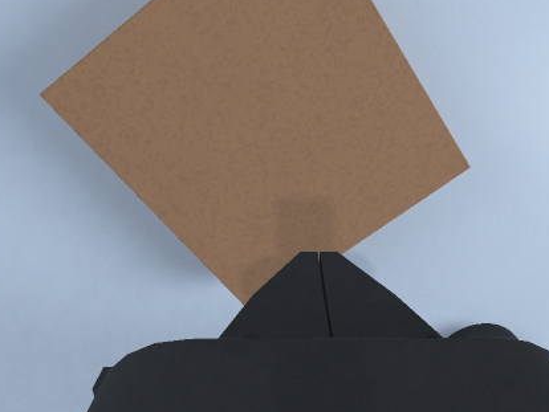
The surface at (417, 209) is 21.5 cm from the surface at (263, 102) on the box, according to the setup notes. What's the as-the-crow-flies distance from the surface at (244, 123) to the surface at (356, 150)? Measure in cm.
9.6 cm
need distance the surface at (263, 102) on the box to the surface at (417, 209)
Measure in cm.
21.5 cm
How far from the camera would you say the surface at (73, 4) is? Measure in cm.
33.5 cm
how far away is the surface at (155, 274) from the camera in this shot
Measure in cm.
43.8 cm
